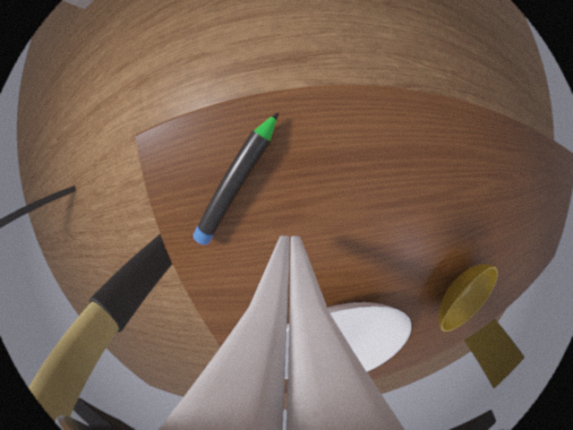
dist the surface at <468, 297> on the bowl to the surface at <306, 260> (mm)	336
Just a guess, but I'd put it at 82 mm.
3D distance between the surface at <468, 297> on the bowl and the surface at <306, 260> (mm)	336
